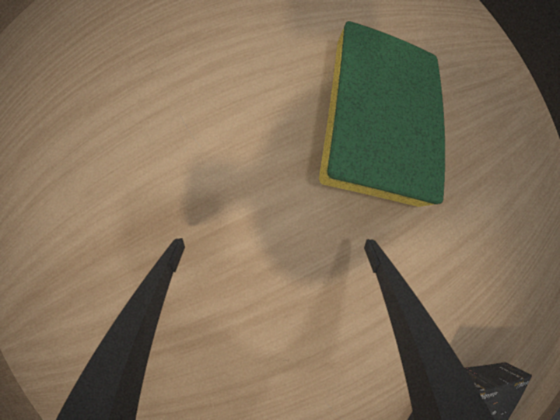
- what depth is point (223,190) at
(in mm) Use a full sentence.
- The z-distance from the camera to point (223,190) is 136 millimetres.
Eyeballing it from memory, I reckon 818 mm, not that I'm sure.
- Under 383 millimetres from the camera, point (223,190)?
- Yes
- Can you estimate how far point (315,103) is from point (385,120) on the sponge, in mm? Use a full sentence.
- Between point (385,120) on the sponge and point (315,103), the distance is 46 millimetres.
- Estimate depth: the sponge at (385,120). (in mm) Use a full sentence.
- The sponge at (385,120) has a depth from the camera of 121 millimetres.
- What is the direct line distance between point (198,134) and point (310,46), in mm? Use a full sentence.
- Measured in 3D, the distance from point (198,134) to point (310,46) is 100 millimetres.
